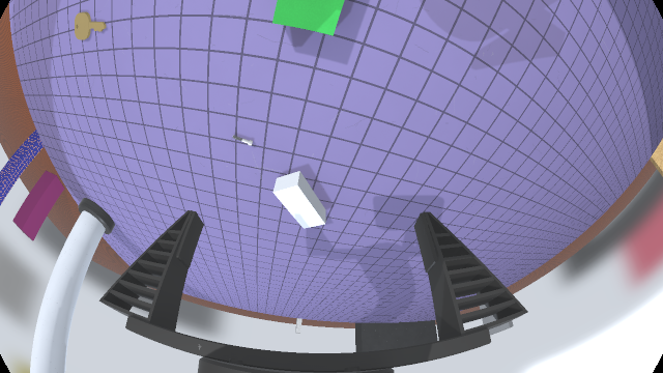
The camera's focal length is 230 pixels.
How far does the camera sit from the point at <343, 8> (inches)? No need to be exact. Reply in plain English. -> The point at <343, 8> is at a depth of 4 inches.
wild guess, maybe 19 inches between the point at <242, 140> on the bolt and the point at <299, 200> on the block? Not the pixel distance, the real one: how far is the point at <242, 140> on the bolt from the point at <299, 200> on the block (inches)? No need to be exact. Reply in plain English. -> The segment joining the point at <242, 140> on the bolt and the point at <299, 200> on the block has a length of 3 inches.
